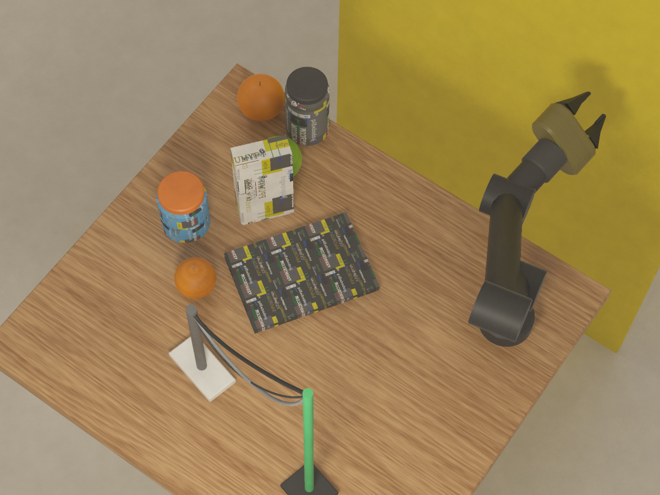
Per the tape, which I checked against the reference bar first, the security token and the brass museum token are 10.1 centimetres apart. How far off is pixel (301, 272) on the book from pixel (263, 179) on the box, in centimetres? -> 17 centimetres
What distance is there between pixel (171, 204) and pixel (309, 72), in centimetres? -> 32 centimetres
